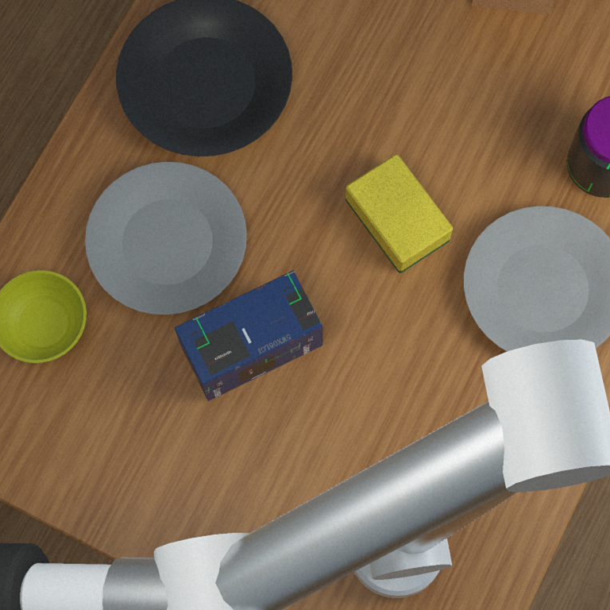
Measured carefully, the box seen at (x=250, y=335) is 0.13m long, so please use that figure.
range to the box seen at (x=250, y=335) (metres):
1.38
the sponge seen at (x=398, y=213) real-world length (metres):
0.1
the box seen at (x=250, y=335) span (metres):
0.13
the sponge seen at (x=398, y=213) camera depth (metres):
1.45
